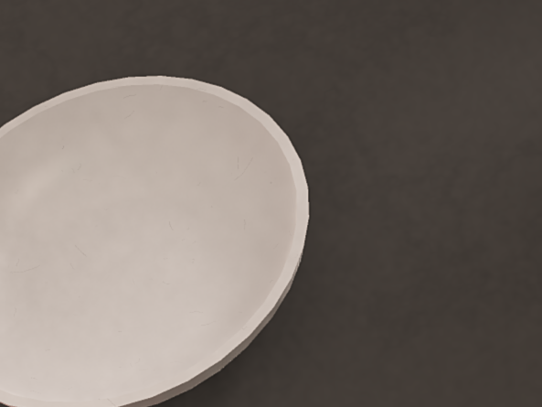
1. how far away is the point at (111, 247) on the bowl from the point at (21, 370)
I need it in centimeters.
Somewhere around 4.6 cm.
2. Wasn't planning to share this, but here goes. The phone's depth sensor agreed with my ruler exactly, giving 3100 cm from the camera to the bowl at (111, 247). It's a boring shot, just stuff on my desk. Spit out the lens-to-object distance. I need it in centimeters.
About 51 cm, going by the photo. Is 3100 cm a typo?
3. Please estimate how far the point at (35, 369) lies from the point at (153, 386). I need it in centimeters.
They're about 4.9 cm apart.
